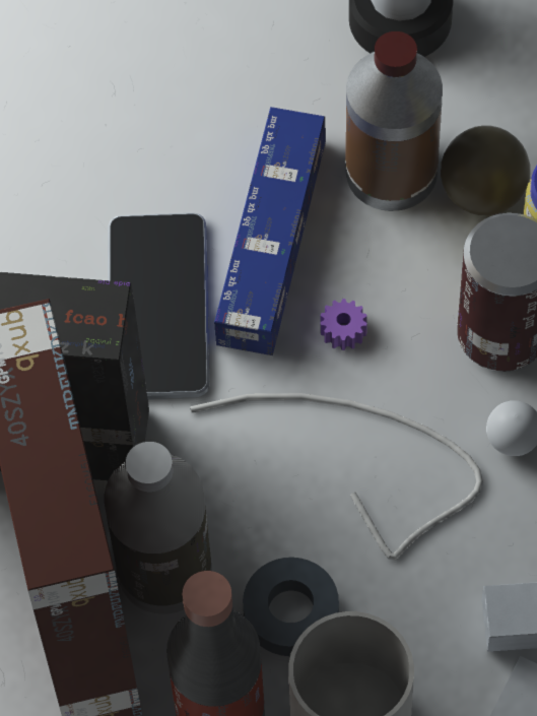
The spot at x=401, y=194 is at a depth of 2 m.
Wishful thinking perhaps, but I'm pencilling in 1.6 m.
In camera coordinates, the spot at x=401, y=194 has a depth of 2 m.
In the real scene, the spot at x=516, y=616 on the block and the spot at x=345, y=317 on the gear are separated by 0.3 m, point to point.
